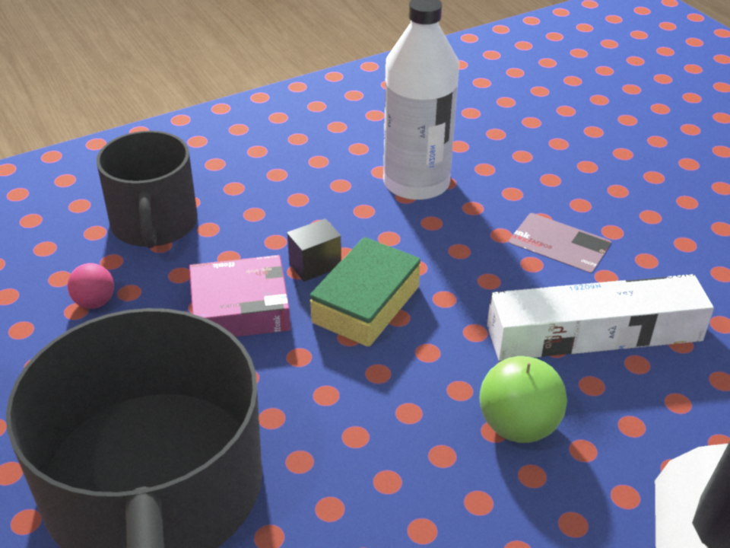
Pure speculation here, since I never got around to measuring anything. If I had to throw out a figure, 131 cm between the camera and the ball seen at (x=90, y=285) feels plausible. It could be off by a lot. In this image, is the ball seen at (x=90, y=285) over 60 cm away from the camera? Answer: Yes
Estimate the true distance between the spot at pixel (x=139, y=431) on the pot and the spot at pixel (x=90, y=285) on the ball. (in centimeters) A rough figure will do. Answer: About 15 cm
